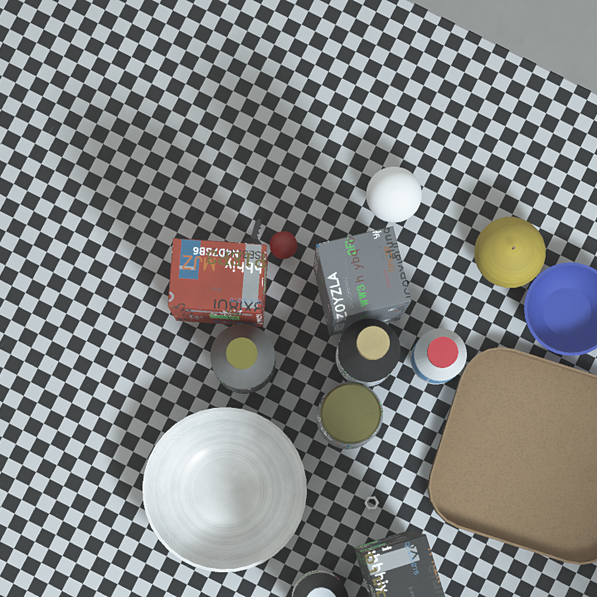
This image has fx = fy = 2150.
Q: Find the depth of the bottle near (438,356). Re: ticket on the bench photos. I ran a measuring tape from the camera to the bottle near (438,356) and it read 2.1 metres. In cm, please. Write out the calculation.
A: Distance from the camera = 210.0 cm, as given
There's nothing to calculate: the depth is 210.0 cm.
